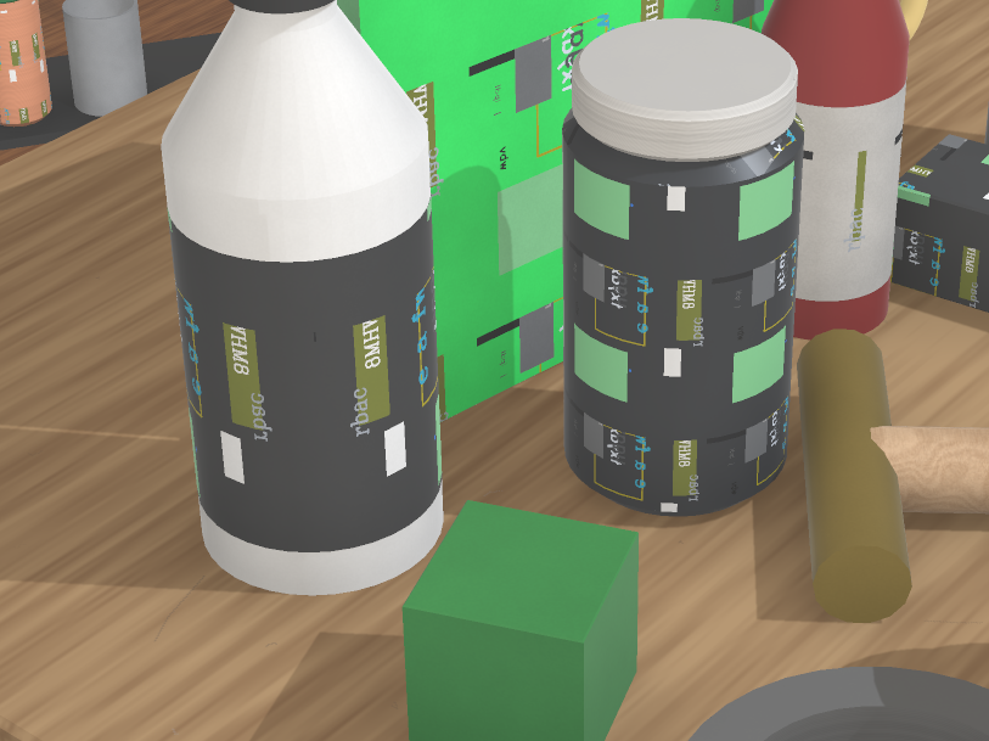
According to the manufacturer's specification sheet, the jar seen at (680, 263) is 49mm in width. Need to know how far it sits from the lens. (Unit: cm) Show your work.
Real size = 4.9 cm, as given
Endpoints: (563, 267), (796, 267)
Size in pixels = 796 − 563 = 233 px
Focal length ≈ 2450 px
Depth = focal length × real size ÷ size in pixels = 2450 × 4.9 ÷ 233 = 51.5 cm
